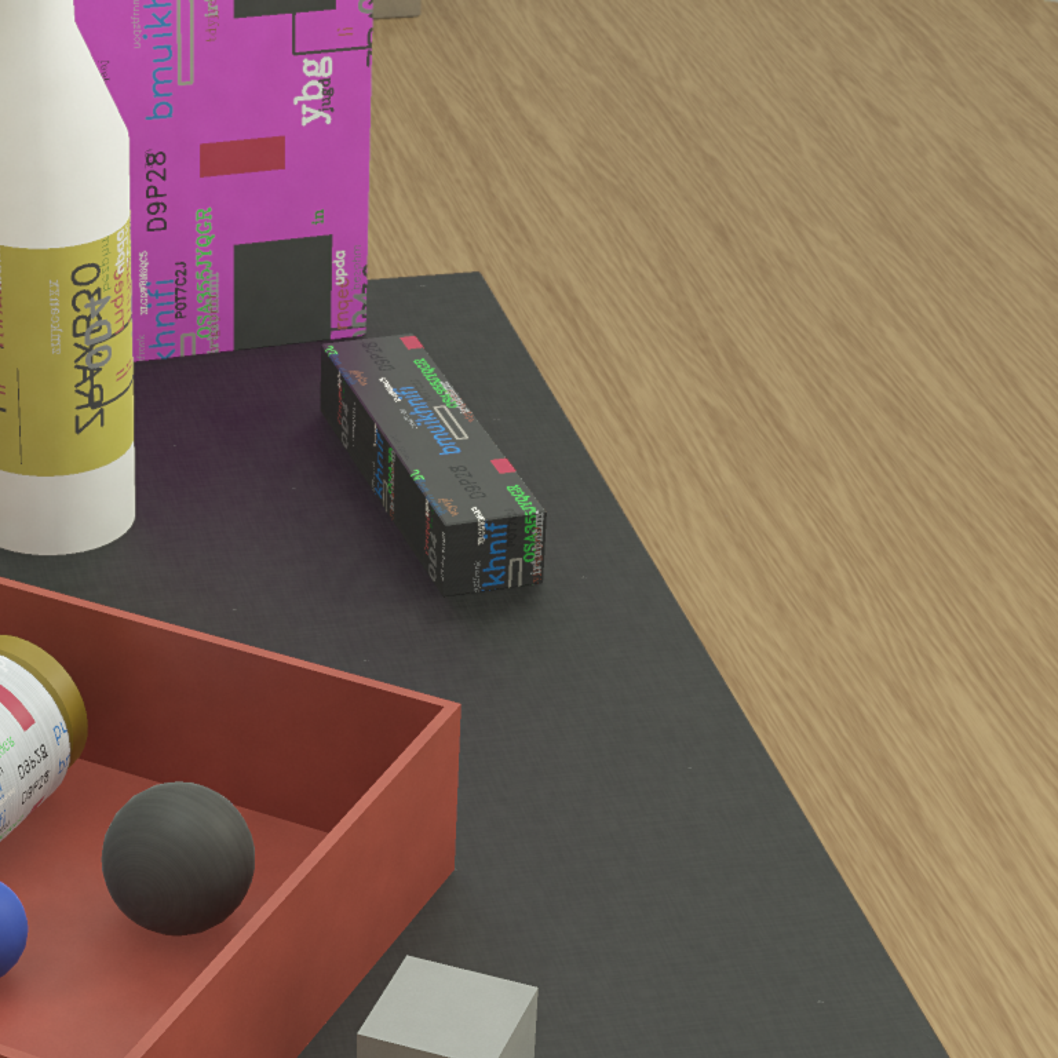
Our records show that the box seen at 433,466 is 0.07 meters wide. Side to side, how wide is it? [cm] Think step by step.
Actual size = 7.0 cm (your figure)
No estimate is needed, so the answer is 7.0 cm.
